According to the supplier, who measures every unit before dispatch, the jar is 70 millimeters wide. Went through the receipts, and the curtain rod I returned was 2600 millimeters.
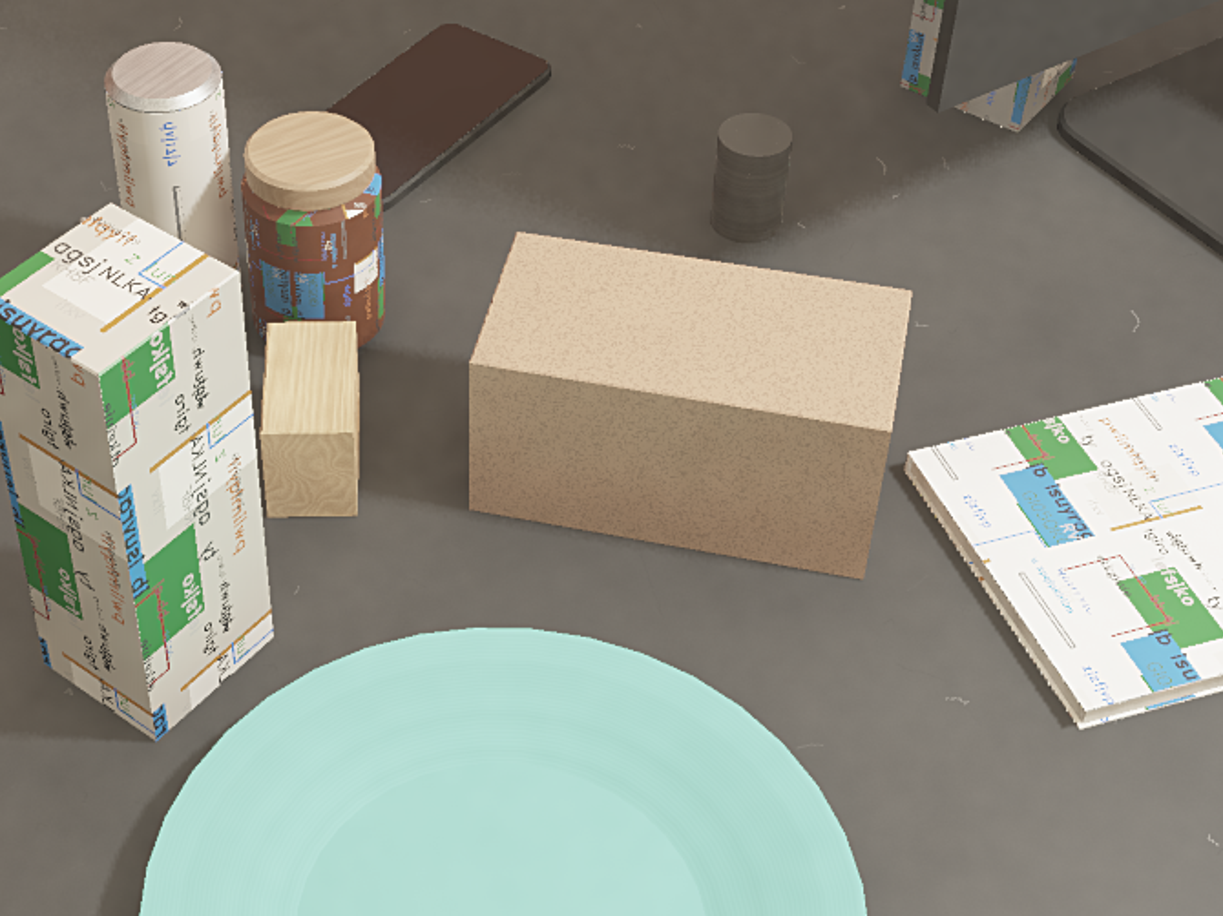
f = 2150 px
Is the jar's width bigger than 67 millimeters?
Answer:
yes
